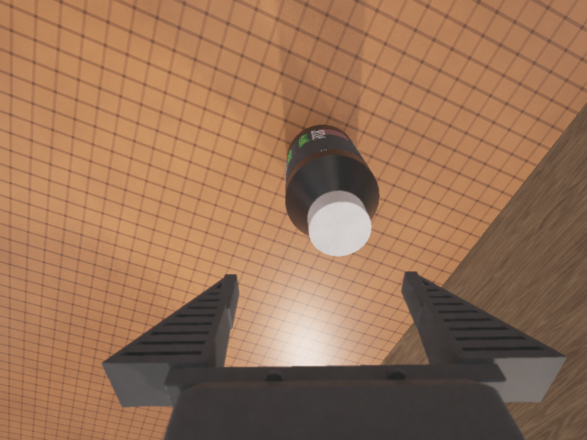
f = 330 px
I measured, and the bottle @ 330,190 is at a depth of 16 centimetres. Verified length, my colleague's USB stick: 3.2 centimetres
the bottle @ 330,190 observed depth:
16 centimetres
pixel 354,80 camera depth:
22.3 centimetres
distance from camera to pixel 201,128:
23.7 centimetres
